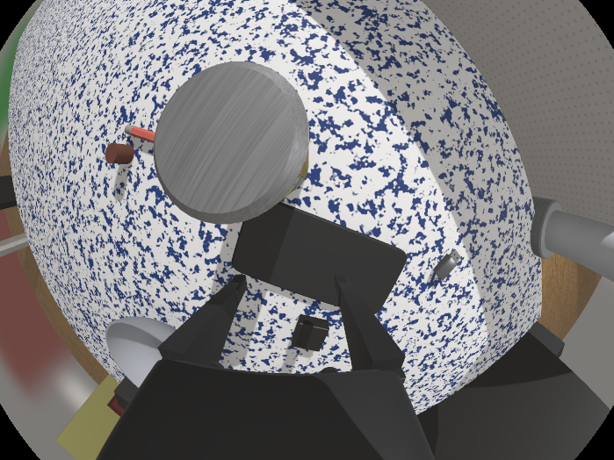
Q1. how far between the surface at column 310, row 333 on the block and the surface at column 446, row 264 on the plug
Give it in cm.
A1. 15.7

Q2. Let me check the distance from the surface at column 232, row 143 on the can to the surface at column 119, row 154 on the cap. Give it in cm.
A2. 20.4

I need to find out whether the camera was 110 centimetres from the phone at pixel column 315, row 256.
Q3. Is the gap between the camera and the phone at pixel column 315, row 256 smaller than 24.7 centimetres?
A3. yes

